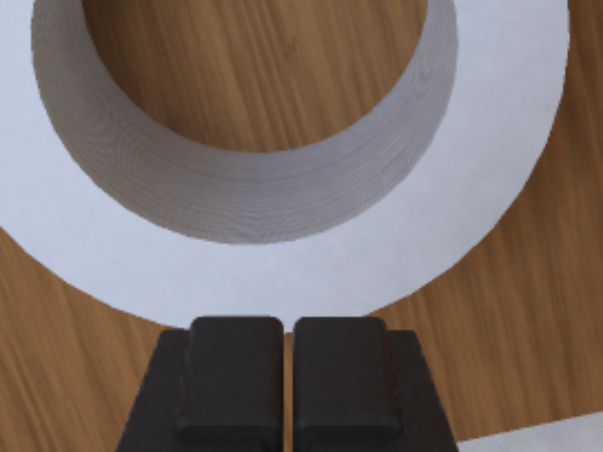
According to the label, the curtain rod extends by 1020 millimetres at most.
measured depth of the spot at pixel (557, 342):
279 millimetres
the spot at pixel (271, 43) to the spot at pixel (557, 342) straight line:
104 millimetres
